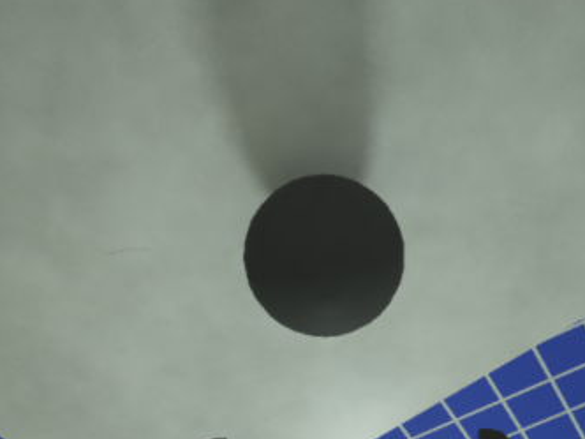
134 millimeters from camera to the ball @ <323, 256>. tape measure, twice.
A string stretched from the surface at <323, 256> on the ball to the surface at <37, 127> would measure 121 millimeters.
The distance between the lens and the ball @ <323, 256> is 134 millimeters.
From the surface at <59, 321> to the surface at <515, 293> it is 208 millimeters.
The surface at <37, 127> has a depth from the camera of 172 millimeters.
